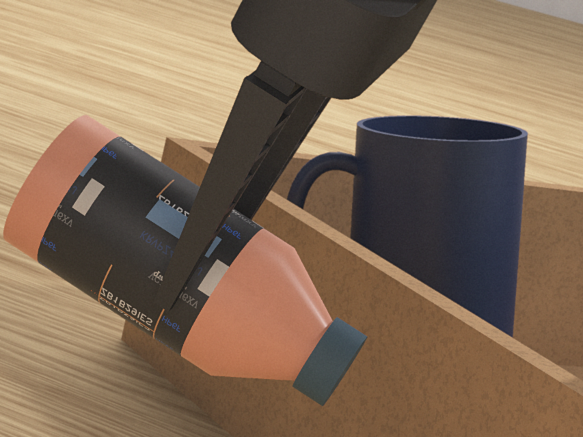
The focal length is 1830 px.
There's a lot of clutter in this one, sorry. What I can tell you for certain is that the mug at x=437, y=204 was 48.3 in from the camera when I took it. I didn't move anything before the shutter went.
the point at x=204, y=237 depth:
32 in.
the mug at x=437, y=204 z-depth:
48.3 in.
